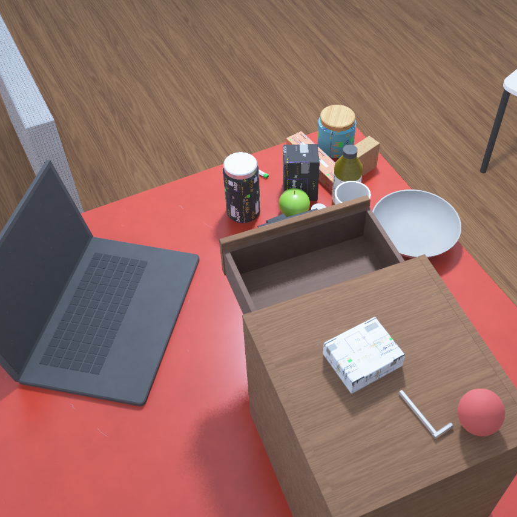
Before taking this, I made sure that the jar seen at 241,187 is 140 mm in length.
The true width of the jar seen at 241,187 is 65 mm.
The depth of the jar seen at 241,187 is 1311 mm.
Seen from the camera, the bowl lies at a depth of 1413 mm.
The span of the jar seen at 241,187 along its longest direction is 140 mm.
